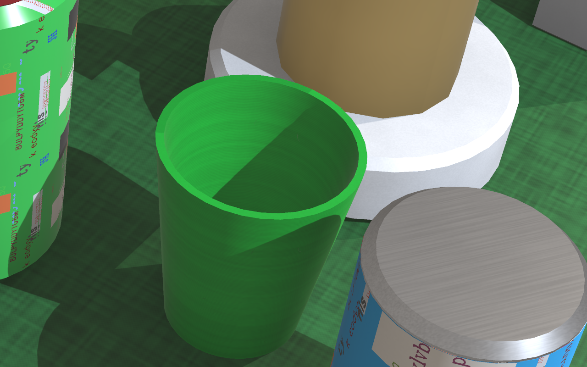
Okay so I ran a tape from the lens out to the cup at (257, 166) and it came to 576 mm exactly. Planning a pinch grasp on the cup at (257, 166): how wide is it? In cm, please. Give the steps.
Depth = 57.6 cm (given)
Opposite edges: (159, 220), (348, 211)
Apparent size = √((348 − 159)² + (220 − 211)²) = 189 px
Focal length ≈ 1650 px
Real size = depth × apparent size / focal length = 57.6 × 189 / 1650 = 6.6 cm
